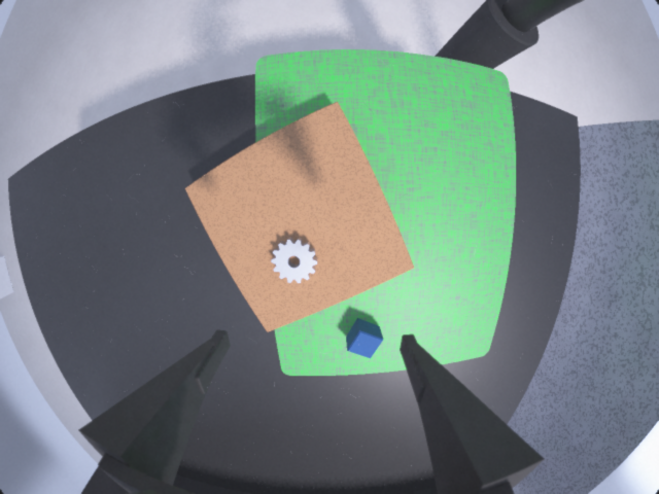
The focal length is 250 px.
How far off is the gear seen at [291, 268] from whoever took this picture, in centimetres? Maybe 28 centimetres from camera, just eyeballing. 23.1
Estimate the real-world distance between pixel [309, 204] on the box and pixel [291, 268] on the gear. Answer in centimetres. 6
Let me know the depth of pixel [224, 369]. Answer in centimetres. 31.8
